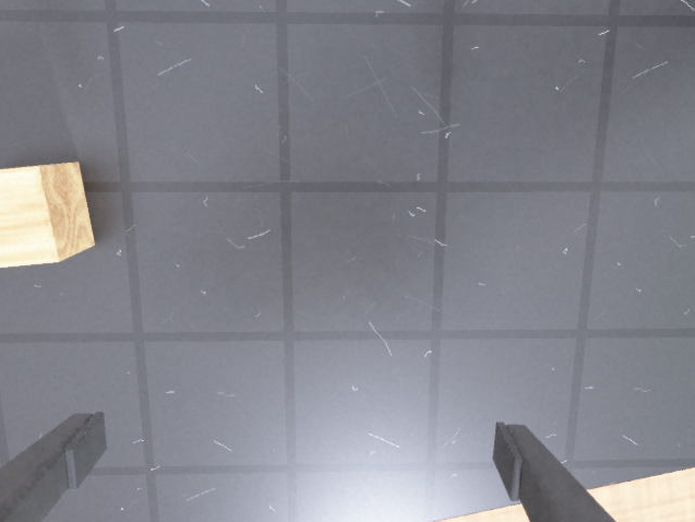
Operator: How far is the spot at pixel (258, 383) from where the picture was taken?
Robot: ~20.9 cm
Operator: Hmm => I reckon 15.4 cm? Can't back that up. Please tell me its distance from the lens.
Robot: ~20.9 cm
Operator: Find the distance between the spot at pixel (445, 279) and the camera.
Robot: ~20.2 cm
